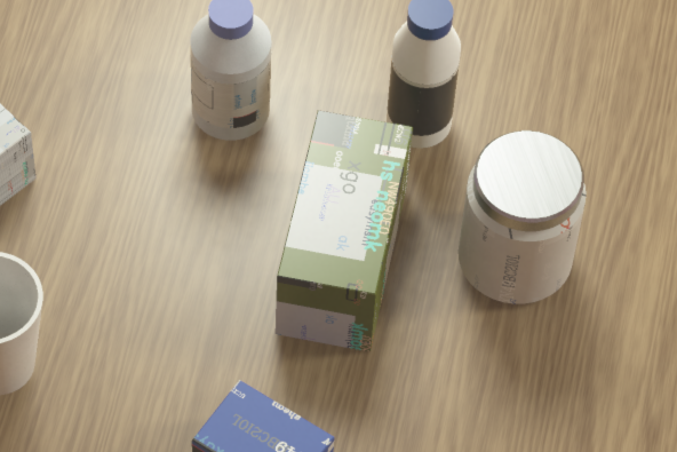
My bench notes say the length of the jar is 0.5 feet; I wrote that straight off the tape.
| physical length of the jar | 0.5 feet. |
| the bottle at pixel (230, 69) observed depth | 7.6 feet. |
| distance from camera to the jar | 7.2 feet. |
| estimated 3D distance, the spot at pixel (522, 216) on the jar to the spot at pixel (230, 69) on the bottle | 1 foot. |
